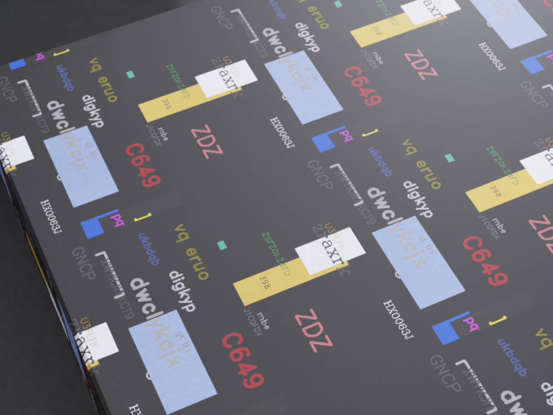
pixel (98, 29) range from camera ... 14 inches
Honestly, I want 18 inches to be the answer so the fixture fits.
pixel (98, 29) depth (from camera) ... 14 inches
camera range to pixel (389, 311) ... 10 inches
